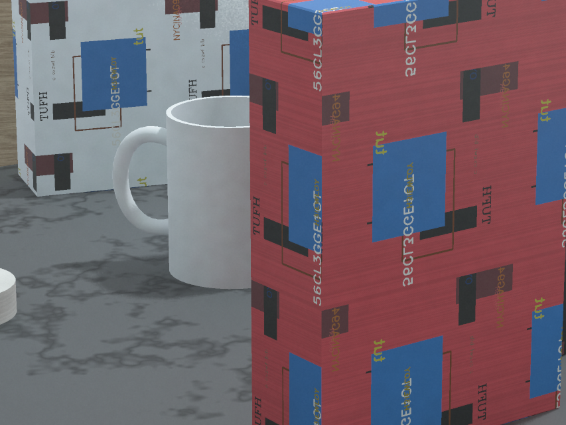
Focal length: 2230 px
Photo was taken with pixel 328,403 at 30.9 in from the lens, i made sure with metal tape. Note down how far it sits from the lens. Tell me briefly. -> Relative to the camera, pixel 328,403 sits at a depth of 30.9 in.
